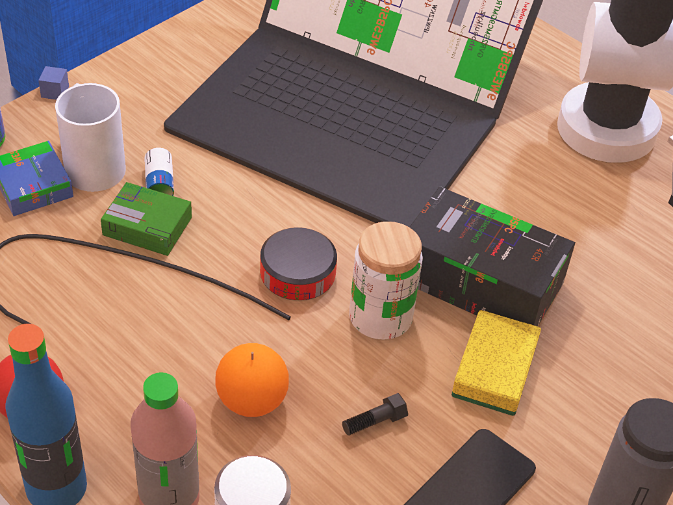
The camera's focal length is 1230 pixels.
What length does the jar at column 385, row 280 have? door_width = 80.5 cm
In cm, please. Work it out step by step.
Depth ≈ 128.4 cm
Edges: (379, 339), (392, 221)
Apparent size = sqrt((392 - 379)^2 + (339 - 221)^2) = 119 px
Actual size = depth * apparent size / focal length = 128.4 * 119 / 1230 = 12.4 cm
